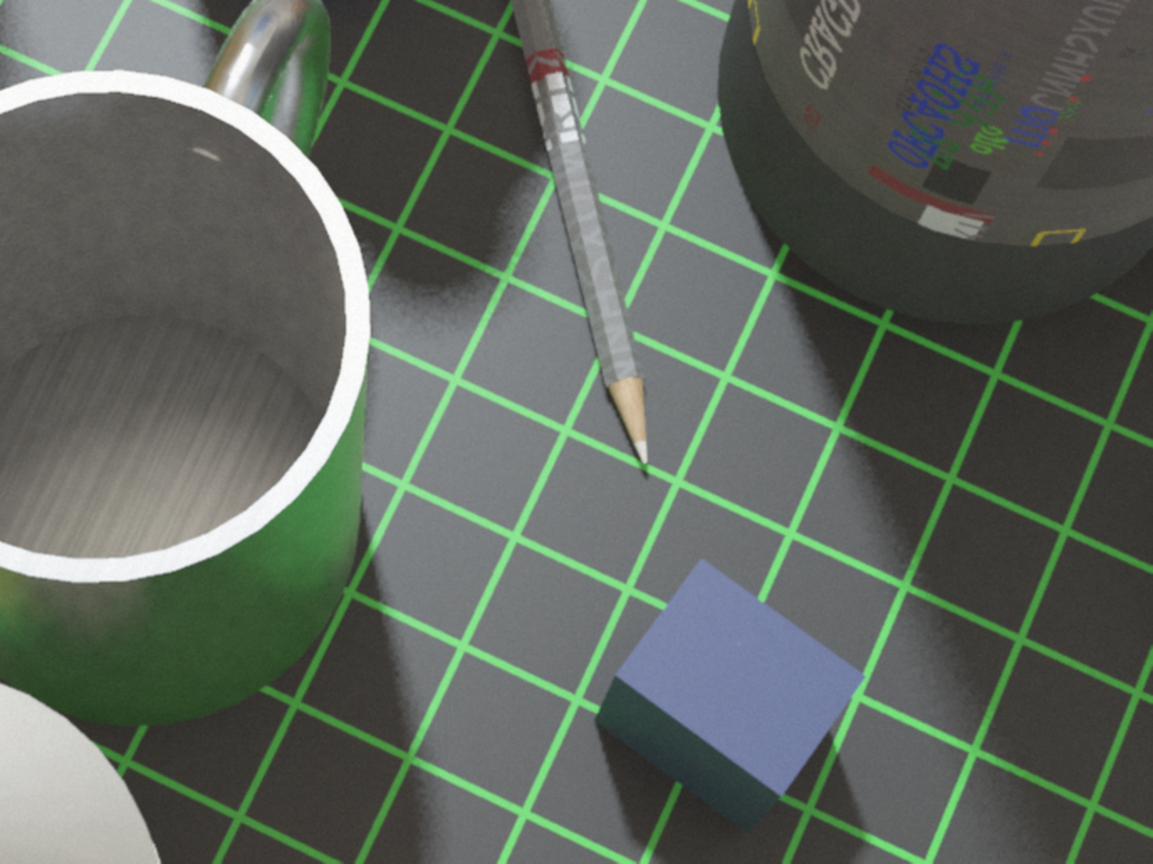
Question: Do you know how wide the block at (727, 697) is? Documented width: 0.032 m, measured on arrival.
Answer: 0.032 m.

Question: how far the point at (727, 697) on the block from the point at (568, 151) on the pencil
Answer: 0.112 m.

